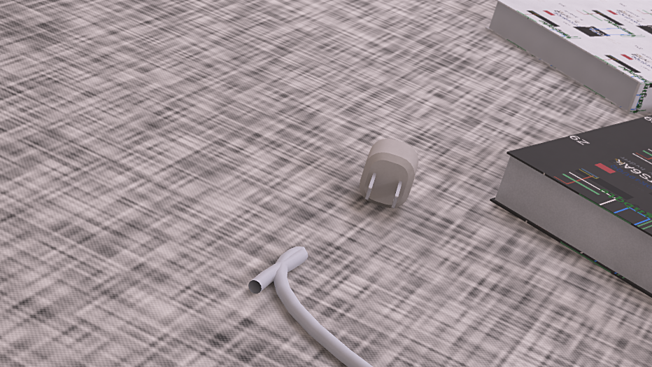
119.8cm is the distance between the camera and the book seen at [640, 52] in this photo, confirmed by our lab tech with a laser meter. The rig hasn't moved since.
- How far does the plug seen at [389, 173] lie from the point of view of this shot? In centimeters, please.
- 83.3 cm
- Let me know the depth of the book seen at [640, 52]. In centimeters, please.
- 119.8 cm
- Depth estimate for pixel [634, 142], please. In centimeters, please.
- 96.4 cm
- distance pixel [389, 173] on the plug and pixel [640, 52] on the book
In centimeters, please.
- 44.6 cm
